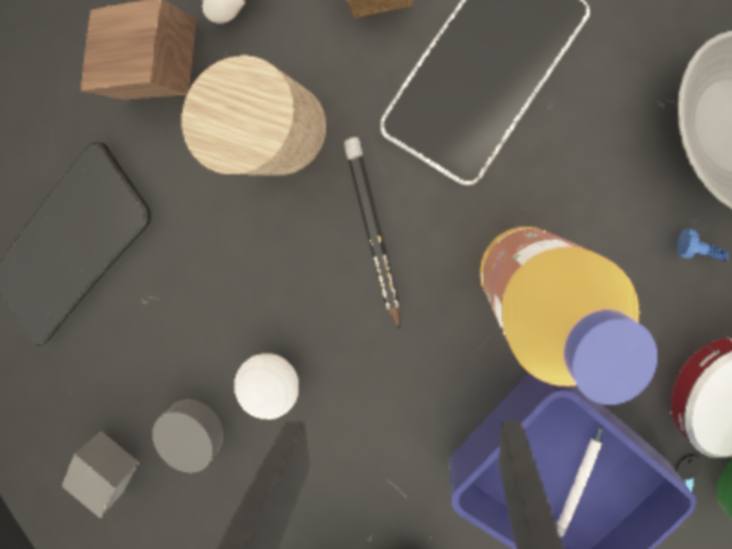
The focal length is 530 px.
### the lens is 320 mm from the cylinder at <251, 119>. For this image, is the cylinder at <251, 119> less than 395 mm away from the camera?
yes

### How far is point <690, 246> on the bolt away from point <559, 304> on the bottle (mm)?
224 mm

